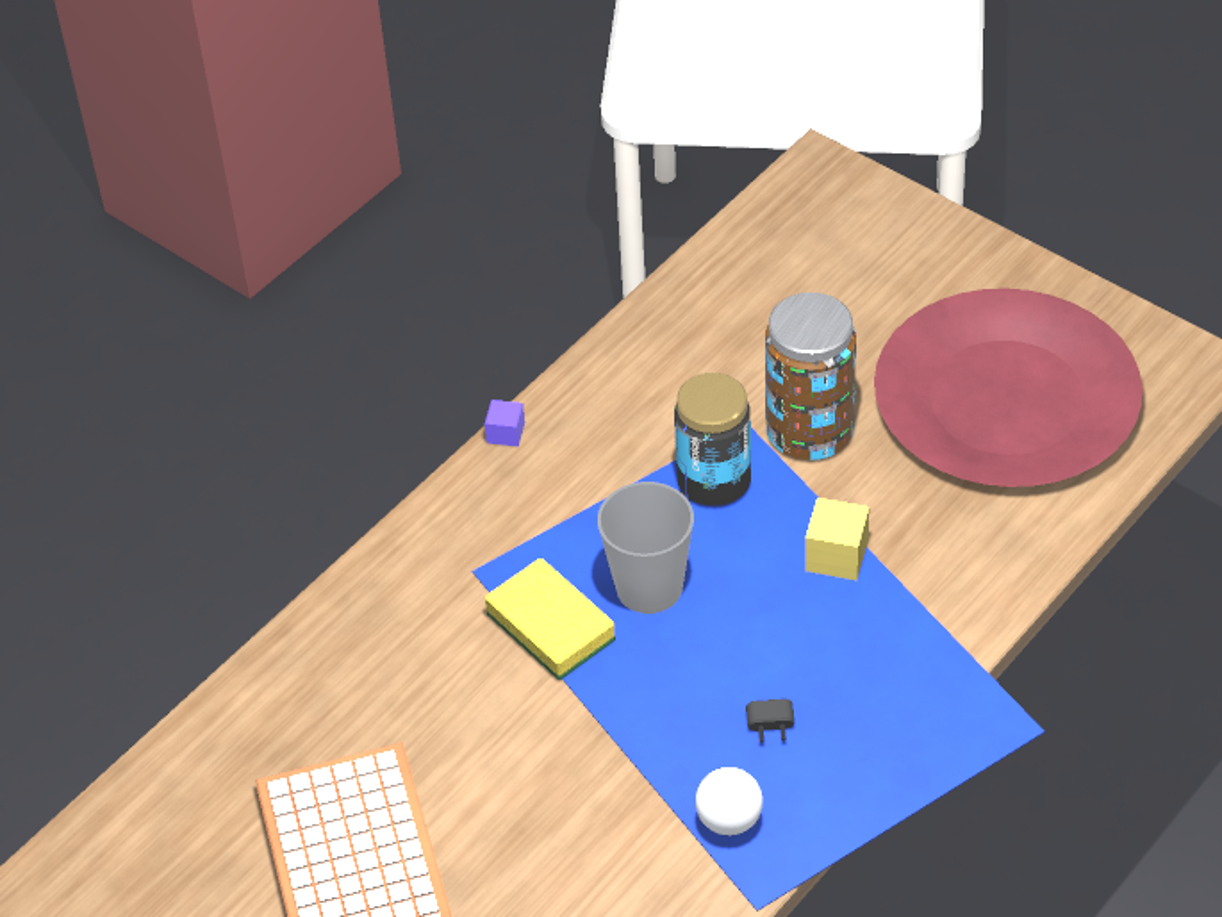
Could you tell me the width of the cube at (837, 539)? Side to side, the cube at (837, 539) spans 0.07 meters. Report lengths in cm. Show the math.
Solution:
Actual size = 7.0 cm (as stated)
No estimate is needed, so the answer is 7.0 cm.
